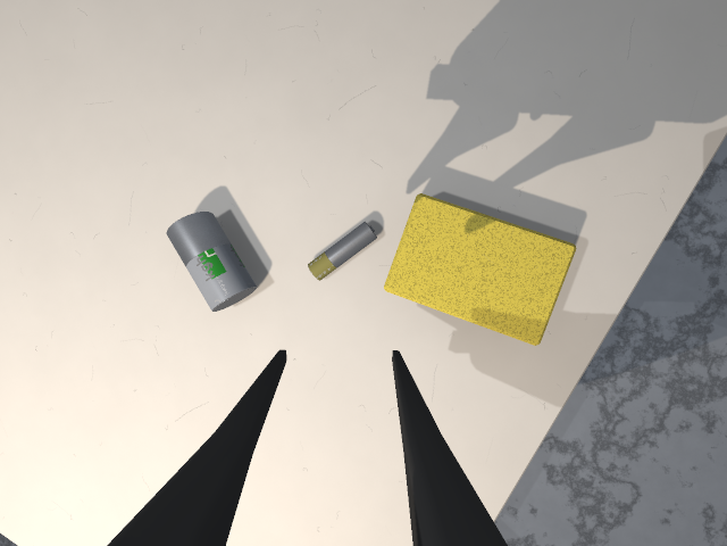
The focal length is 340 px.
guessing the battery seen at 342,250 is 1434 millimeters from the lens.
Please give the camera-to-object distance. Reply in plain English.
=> The battery seen at 342,250 is at a depth of 227 millimeters.
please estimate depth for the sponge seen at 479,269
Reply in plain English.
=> The distance between the lens and the sponge seen at 479,269 is 201 millimeters.
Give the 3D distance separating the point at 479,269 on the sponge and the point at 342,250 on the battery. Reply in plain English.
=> The Euclidean distance from the point at 479,269 on the sponge to the point at 342,250 on the battery measures 88 millimeters.
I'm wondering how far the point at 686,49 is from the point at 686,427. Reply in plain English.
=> The Euclidean distance from the point at 686,427 to the point at 686,49 measures 1208 millimeters.
